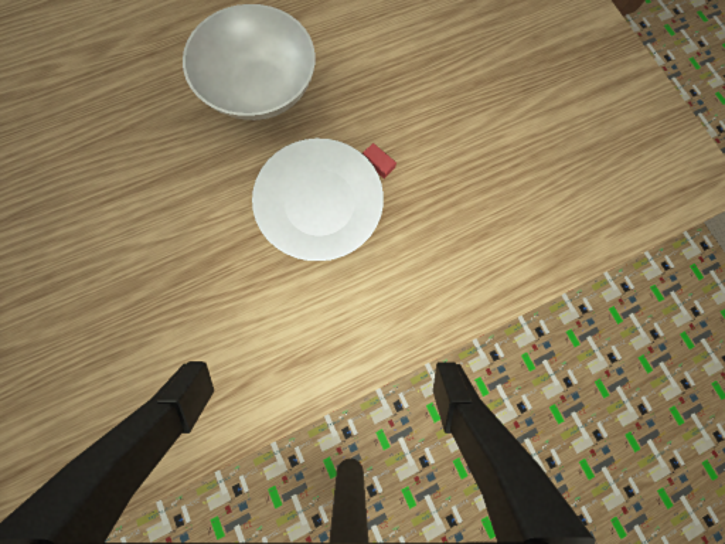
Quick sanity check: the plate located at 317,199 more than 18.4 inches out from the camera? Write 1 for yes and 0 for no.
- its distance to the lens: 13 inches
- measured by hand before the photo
0

